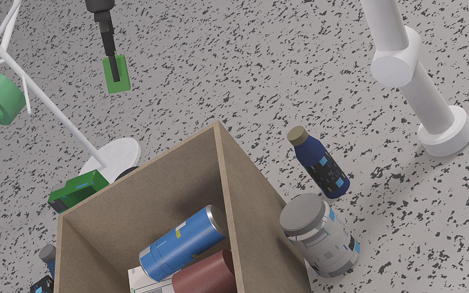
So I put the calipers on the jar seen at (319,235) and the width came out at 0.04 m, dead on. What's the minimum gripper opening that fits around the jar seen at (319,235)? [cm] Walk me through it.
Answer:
True size = 4.0 cm, as given
There's nothing to calculate: the width is 4.0 cm.
